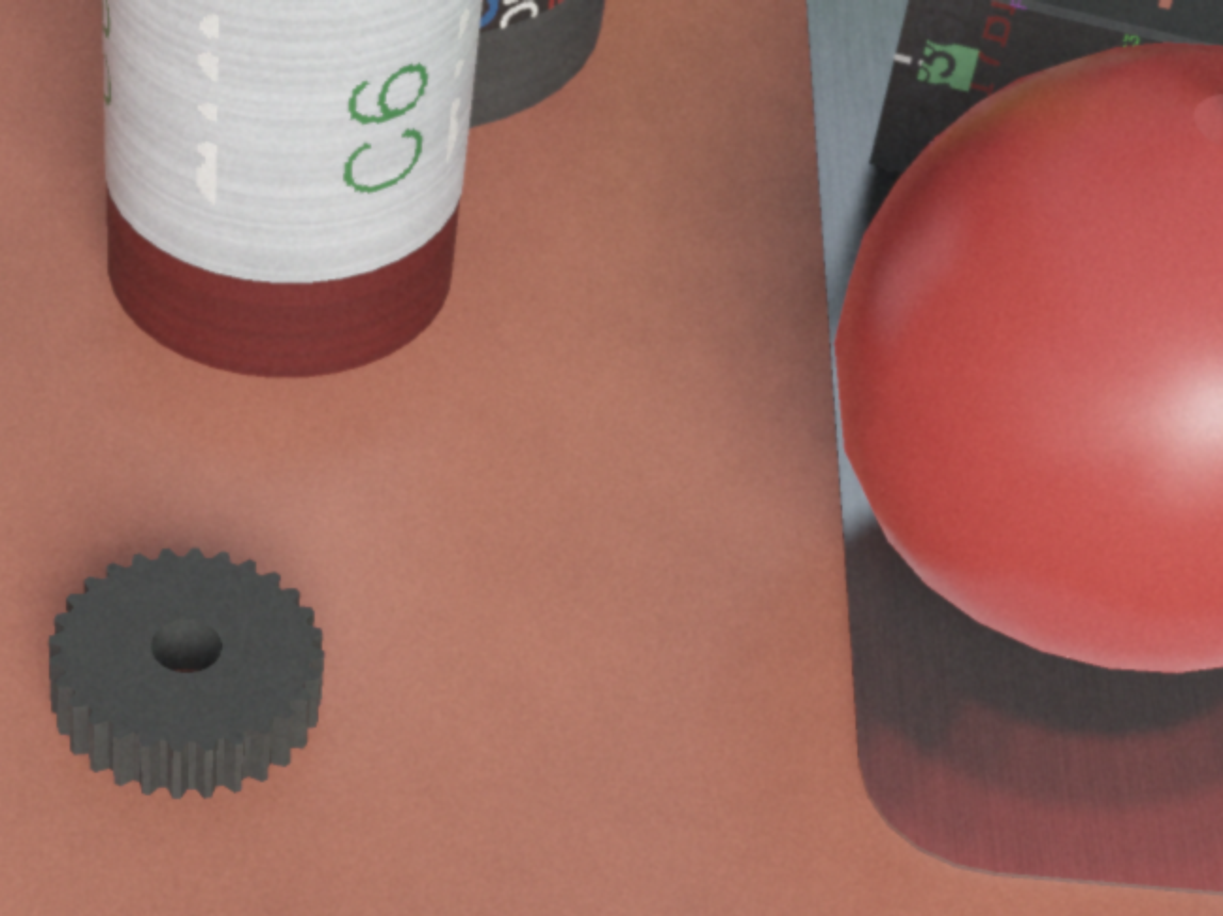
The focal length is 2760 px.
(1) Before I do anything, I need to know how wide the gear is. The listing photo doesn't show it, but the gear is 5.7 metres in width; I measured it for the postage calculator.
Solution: About 0.029 metres, going by the photo. Is 5.7 metres a typo?
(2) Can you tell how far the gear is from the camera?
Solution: 0.287 metres.
